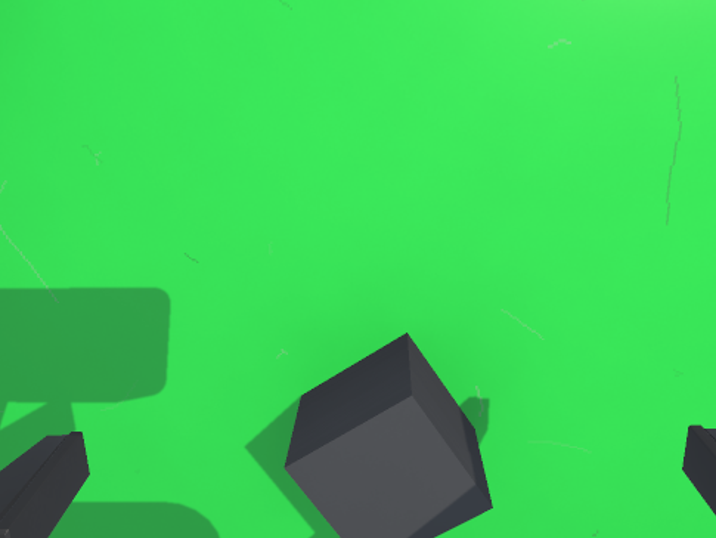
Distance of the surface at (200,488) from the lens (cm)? roughly 20.8 cm
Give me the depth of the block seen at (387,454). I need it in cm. roughly 16 cm
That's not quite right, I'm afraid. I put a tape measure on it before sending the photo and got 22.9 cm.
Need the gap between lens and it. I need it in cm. 22.9 cm
